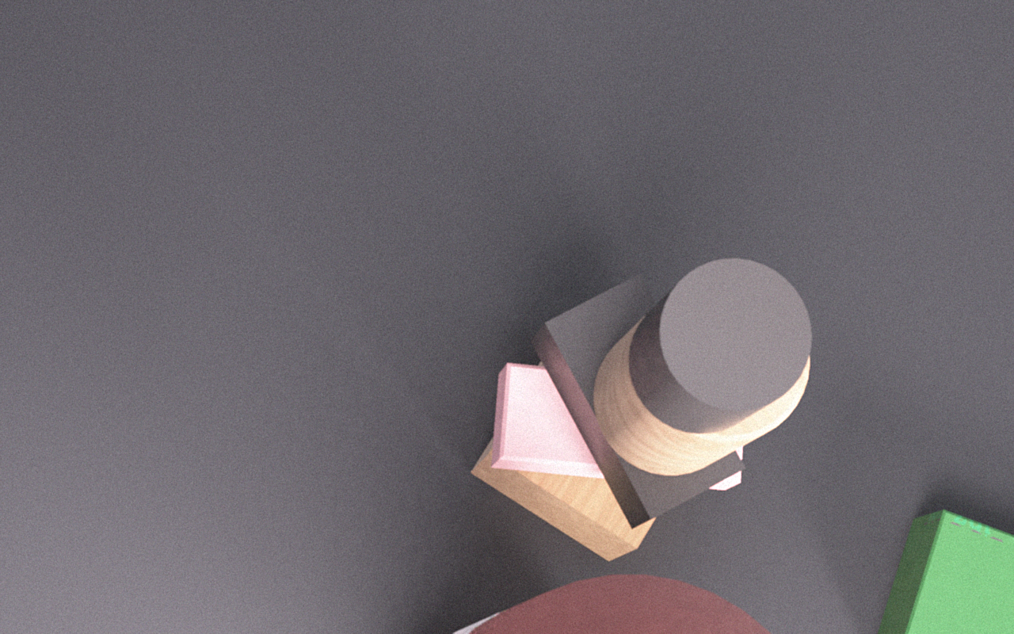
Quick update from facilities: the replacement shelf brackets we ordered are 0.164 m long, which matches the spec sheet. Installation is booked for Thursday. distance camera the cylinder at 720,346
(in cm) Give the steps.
Actual size ≈ 3.4 cm
Edge pixels: (666, 294), (773, 401)
Size in pixels = sqrt((773 - 666)^2 + (401 - 294)^2) = 151 px
Focal length ≈ 2380 px
Distance from the camera = focal length * actual size / size in pixels = 2380 * 3.4 / 151 = 53.6 cm
